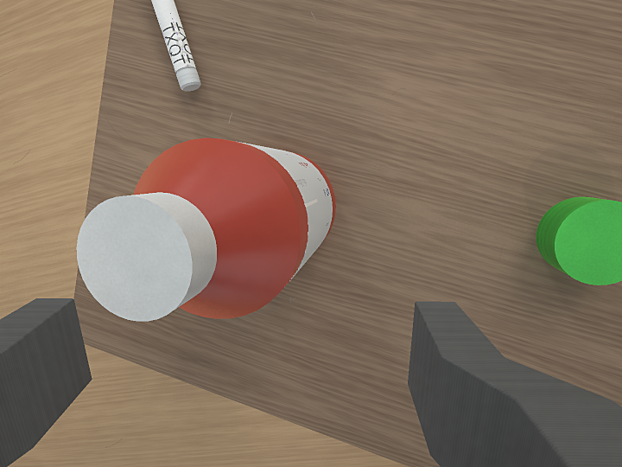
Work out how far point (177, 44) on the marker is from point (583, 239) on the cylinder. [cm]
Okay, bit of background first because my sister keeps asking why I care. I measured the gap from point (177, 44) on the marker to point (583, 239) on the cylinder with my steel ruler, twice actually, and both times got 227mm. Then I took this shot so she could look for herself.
22.7 cm
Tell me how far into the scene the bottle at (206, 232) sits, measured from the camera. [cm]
9.4 cm
